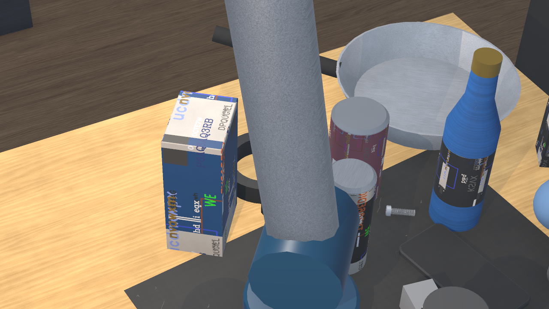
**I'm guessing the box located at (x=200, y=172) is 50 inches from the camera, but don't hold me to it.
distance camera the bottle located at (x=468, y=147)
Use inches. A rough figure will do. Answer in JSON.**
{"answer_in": 43}

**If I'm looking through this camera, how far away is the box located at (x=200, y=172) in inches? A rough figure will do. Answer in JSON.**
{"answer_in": 41}

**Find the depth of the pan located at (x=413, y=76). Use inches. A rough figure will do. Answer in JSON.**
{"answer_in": 55}

